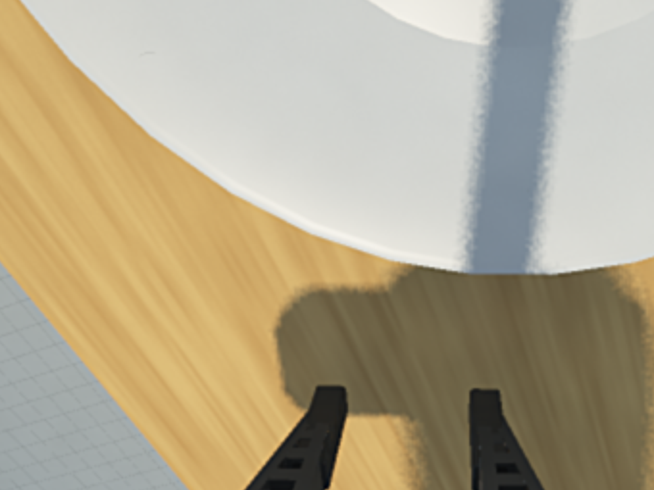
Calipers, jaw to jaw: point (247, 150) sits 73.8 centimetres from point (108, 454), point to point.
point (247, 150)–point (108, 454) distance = 73.8 centimetres
